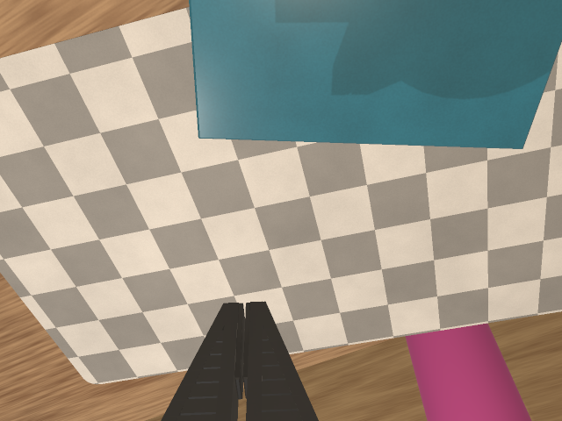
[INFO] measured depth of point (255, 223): 30 cm.
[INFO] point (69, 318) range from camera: 35 cm.
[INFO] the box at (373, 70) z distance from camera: 17 cm.
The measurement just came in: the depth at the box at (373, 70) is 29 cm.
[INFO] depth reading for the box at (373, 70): 29 cm.
